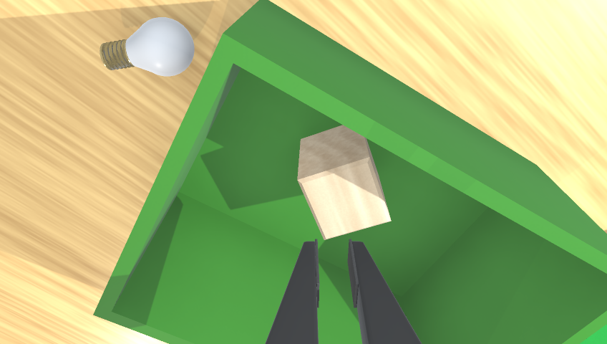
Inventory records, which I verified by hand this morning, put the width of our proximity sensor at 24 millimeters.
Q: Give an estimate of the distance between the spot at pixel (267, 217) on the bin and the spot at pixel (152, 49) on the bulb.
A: Around 107 millimeters.
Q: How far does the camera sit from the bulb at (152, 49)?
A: Depth: 163 millimeters.
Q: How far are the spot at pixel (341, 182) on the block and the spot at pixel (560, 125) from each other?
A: Estimated: 120 millimeters.
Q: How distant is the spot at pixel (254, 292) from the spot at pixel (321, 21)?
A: Straight line: 128 millimeters.
